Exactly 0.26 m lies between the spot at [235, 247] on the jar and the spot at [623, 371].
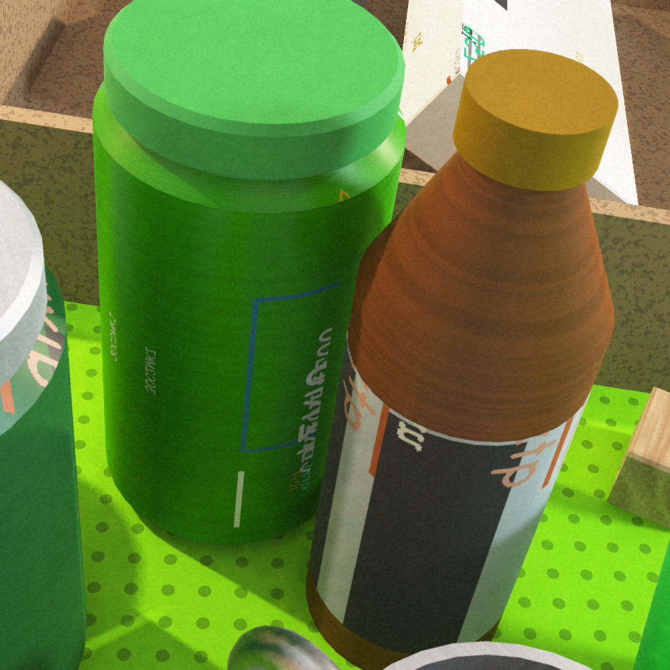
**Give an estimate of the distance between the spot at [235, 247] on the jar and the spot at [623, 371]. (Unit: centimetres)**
It's 26cm.

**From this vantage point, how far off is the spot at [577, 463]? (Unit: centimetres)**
That's 51.1cm.

